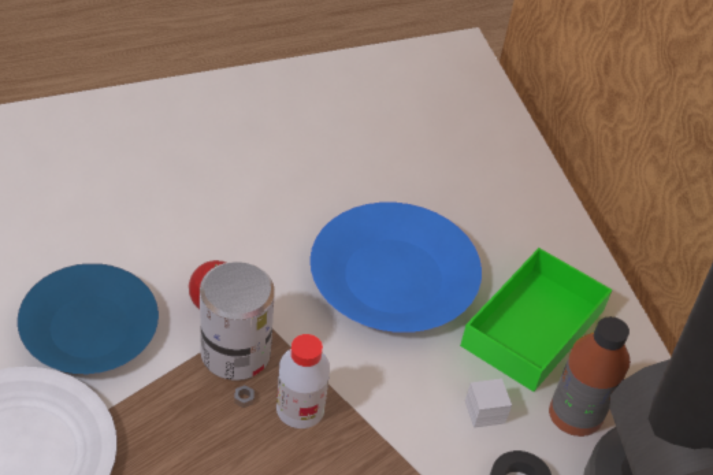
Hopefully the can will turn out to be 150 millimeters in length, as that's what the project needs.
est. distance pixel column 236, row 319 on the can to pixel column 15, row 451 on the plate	256 millimeters
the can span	124 millimeters
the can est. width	70 millimeters
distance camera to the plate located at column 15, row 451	1198 millimeters
